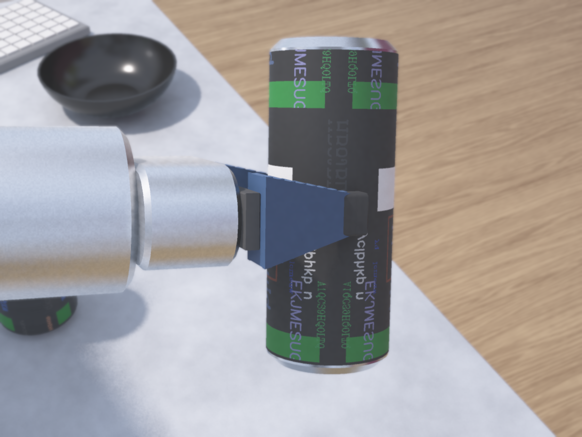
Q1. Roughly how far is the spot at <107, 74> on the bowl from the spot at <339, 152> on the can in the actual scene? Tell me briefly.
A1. Roughly 74.5 centimeters.

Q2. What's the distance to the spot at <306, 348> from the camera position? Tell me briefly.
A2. Looks like 32.8 centimeters.

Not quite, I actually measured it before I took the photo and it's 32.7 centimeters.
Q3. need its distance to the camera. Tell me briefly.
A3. It's 32.7 centimeters.

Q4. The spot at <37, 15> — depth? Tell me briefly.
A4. It's 109.9 centimeters away.

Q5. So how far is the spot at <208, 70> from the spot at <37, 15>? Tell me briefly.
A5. Straight line: 26.2 centimeters.

